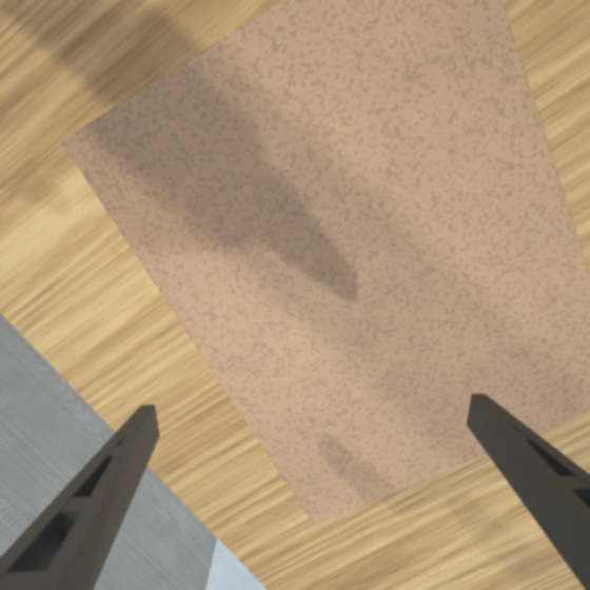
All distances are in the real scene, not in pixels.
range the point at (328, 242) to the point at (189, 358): 14.8 cm
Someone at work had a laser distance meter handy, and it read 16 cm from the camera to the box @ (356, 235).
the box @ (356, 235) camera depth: 16 cm
